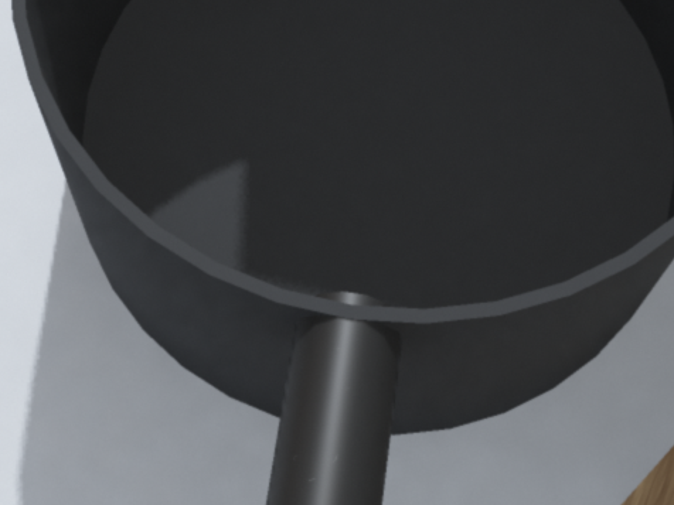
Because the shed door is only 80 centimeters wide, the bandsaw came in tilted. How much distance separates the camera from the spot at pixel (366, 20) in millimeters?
447 mm.
